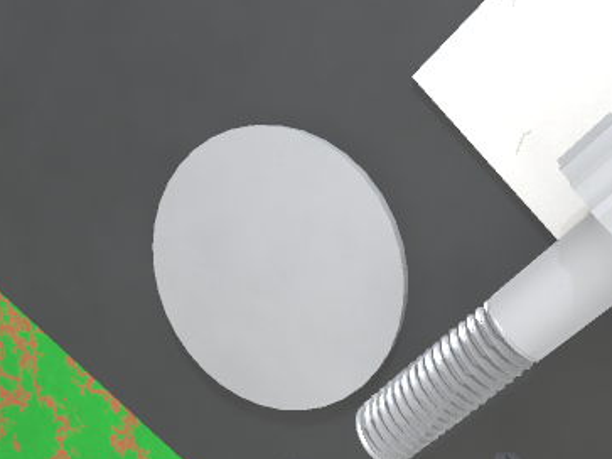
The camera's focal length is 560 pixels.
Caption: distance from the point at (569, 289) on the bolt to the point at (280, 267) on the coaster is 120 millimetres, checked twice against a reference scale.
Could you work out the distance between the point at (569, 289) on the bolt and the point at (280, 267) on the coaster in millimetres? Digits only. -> 120
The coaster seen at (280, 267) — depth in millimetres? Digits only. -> 232
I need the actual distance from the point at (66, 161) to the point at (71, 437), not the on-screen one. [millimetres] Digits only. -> 1572
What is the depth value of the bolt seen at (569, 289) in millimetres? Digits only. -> 141
